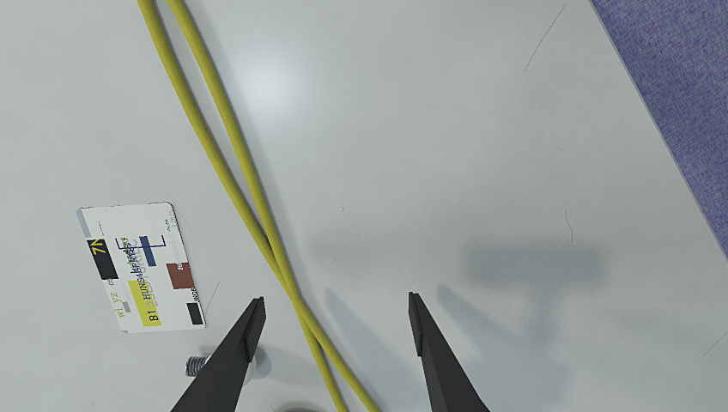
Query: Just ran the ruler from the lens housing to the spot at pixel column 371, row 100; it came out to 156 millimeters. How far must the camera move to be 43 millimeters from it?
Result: 113 millimeters
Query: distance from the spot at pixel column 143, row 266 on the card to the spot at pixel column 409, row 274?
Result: Approximately 128 millimeters
